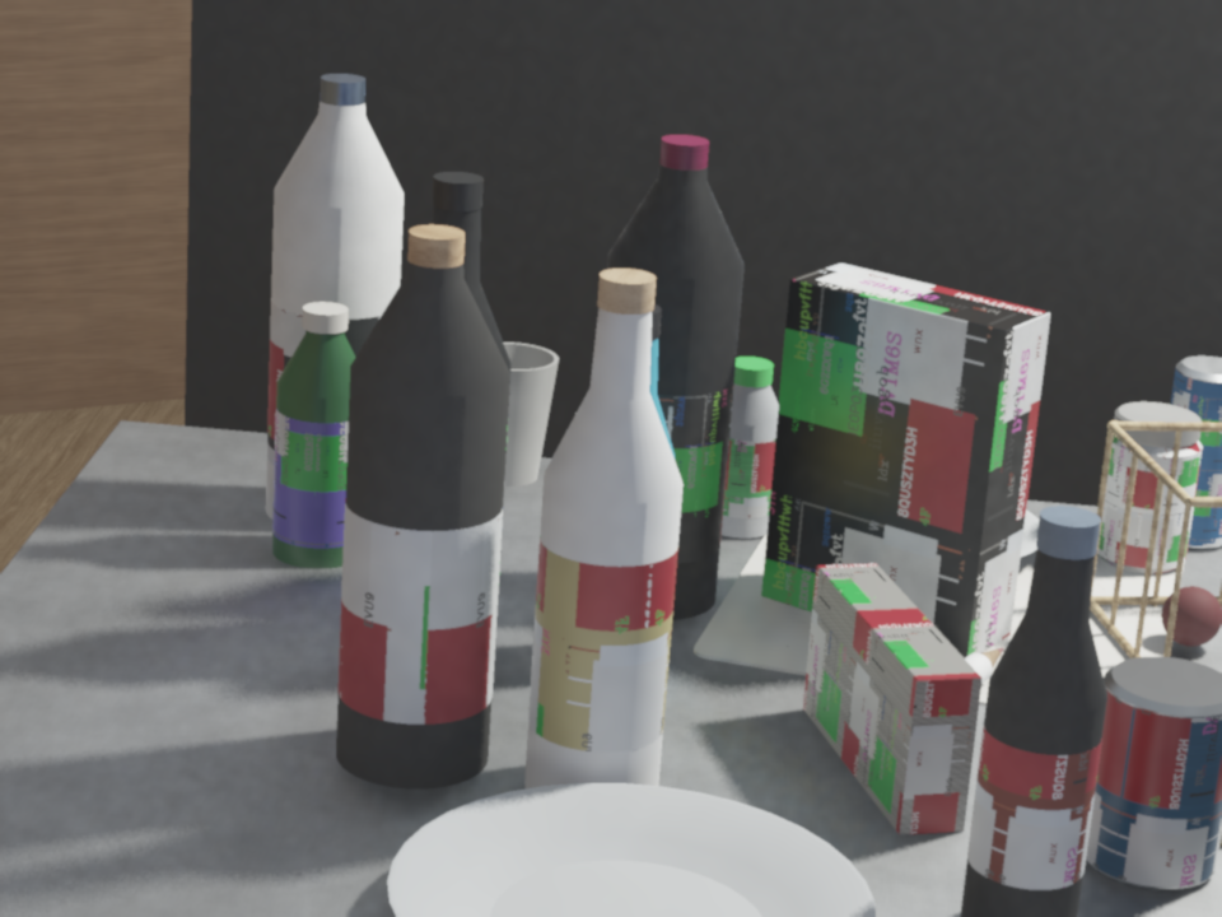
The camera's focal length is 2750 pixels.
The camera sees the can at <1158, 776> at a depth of 1.46 meters.
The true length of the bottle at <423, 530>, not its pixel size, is 0.32 meters.
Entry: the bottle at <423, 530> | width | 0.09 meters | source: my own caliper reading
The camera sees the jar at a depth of 1.98 meters.
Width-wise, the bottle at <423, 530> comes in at 0.09 meters.
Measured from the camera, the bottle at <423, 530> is 1.55 meters away.
